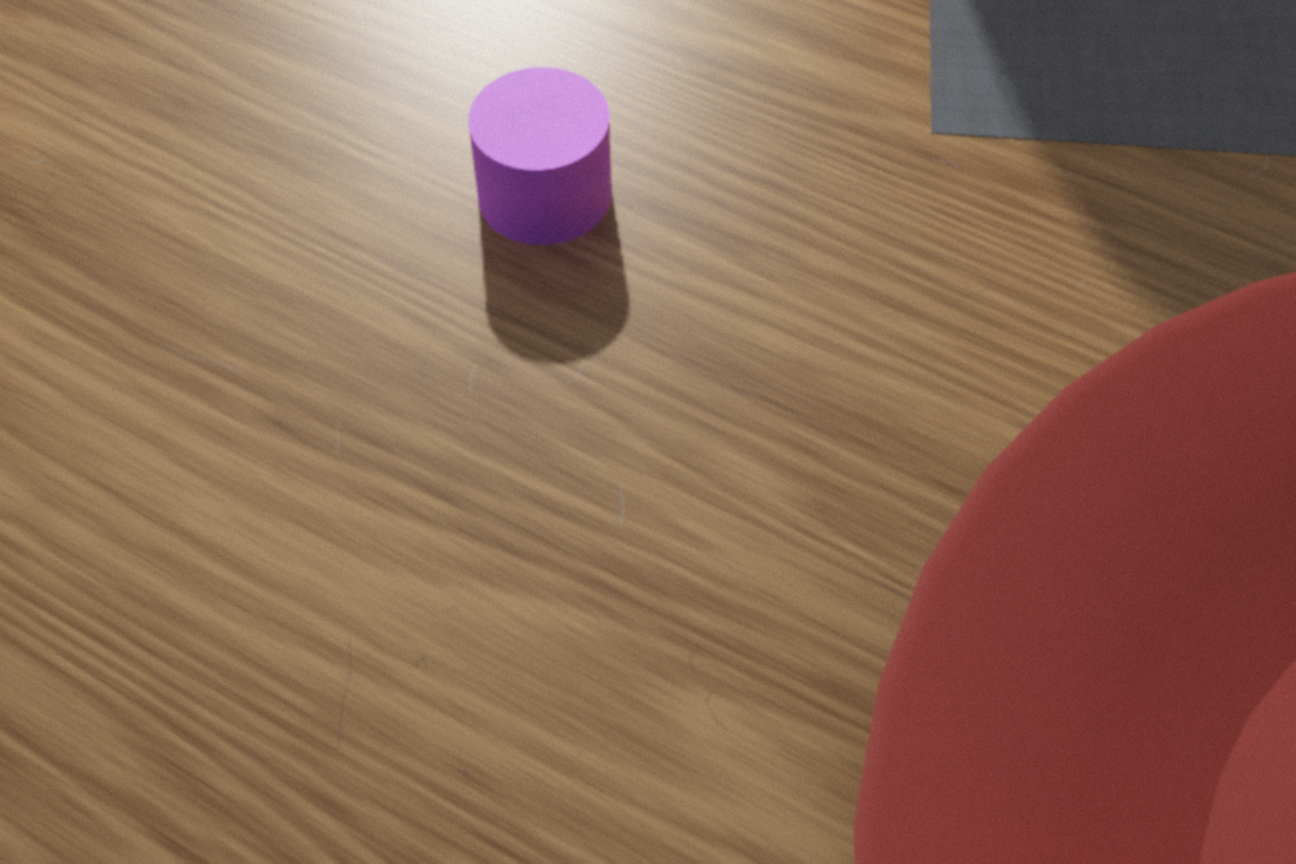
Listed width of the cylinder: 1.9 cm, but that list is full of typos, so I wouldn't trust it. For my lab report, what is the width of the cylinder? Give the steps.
Depth ≈ 29.7 cm
Edges: (473, 159), (610, 151)
Size in the image = √((610 − 473)² + (159 − 151)²) = 137 px
Focal length ≈ 1720 px
True size = depth × size in the image ÷ focal length = 29.7 × 137 ÷ 1720 = 2.4 cm
